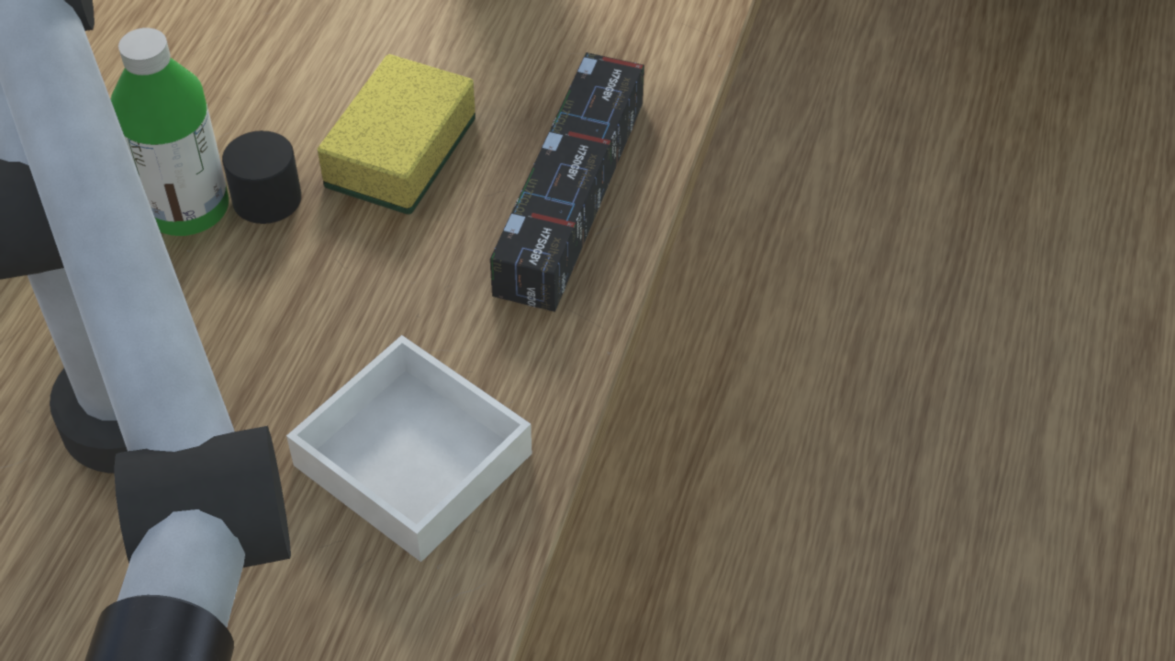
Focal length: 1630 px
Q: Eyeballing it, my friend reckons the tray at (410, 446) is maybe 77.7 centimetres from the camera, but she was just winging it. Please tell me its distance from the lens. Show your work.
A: True size: about 11.5 cm
Endpoints: (339, 389), (484, 499)
Size in pixels = sqrt((484 - 339)^2 + (499 - 389)^2) = 182 px
Distance from the camera = focal length * true size / size in pixels = 1630 * 11.5 / 182 = 103.0 cm
